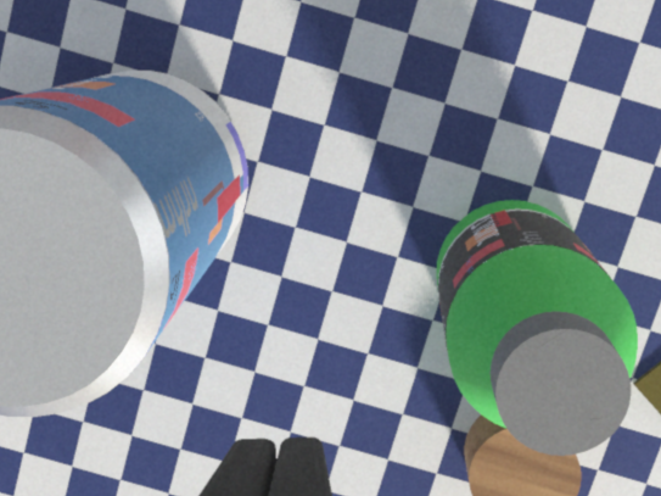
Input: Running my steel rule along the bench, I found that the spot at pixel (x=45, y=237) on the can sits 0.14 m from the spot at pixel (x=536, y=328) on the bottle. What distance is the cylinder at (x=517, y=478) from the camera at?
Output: 0.413 m.
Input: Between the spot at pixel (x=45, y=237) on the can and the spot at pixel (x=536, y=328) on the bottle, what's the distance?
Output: 0.14 m.
